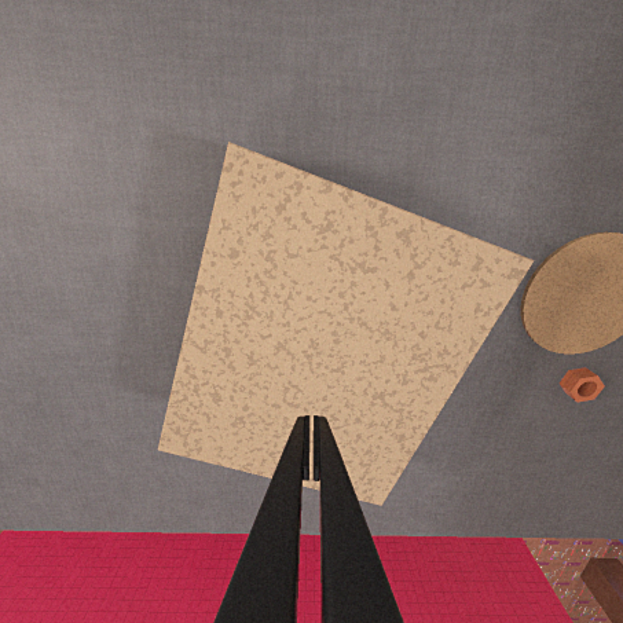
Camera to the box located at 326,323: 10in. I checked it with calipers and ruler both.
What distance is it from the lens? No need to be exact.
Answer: 10in
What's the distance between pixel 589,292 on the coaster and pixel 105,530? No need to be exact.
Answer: about 28in
